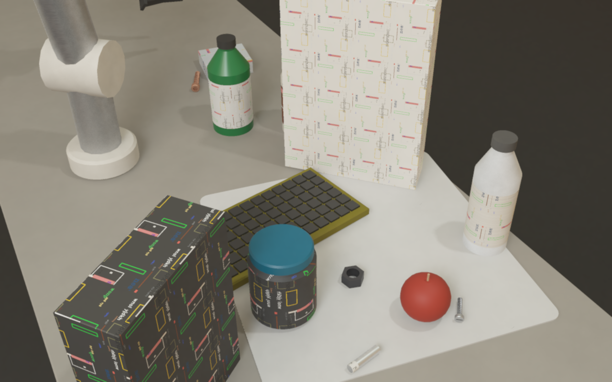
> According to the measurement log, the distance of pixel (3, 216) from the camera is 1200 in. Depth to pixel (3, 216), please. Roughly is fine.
It looks closer to 92 in, so I'd double-check that 1200 in.
